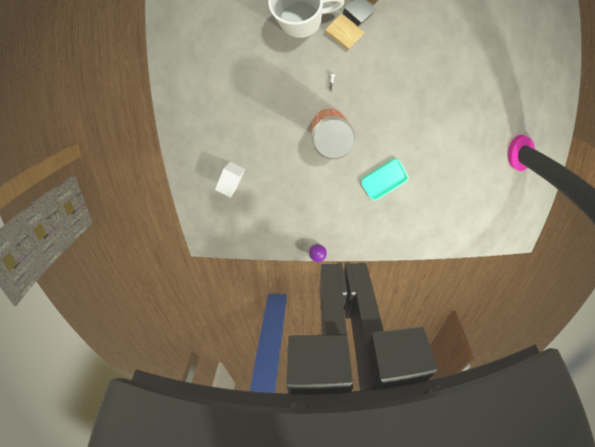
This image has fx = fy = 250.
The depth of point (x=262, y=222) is 576 millimeters.
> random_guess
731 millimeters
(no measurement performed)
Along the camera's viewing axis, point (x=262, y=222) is 576 millimeters out.
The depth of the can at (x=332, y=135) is 340 millimeters.
